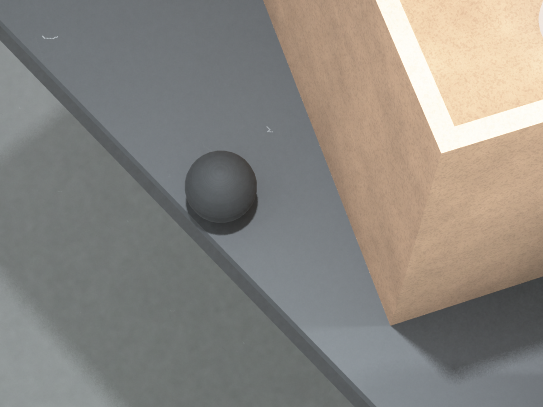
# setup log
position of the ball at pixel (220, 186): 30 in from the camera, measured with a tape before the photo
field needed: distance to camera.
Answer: The camera is 30 in from the ball at pixel (220, 186).
